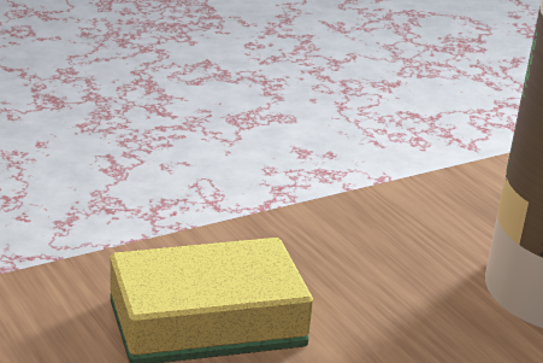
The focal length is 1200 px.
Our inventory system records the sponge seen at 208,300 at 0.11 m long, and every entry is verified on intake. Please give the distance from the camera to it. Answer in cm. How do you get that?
Physical size ≈ 11.0 cm (from the question)
Endpoints: (113, 310), (308, 290)
Size in pixels = √((308 − 113)² + (310 − 290)²) = 196 px
Distance from the camera = focal length × physical size / size in pixels = 1200 × 11.0 / 196 = 67.3 cm
